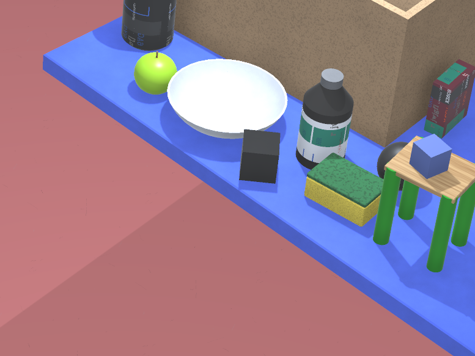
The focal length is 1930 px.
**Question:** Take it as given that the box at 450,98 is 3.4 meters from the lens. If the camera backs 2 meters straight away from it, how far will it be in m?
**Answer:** 5.4 meters

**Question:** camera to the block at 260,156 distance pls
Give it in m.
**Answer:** Approx. 3.26 meters

